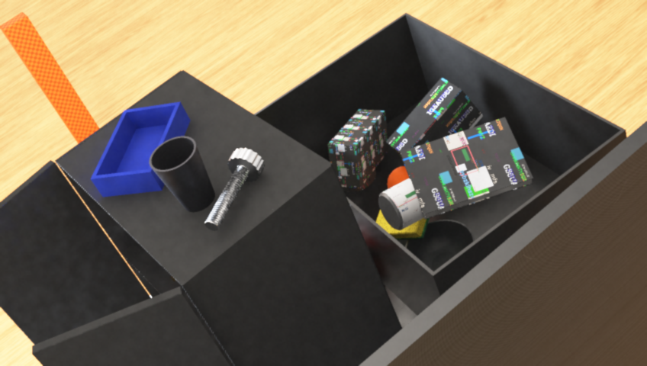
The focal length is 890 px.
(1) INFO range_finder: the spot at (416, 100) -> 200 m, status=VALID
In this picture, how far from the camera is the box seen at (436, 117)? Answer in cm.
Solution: around 167.4 centimetres
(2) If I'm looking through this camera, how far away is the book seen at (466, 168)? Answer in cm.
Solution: around 154 centimetres
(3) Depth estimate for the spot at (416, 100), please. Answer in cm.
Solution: 200 m can't be right. It looks like about 198.4 centimetres.
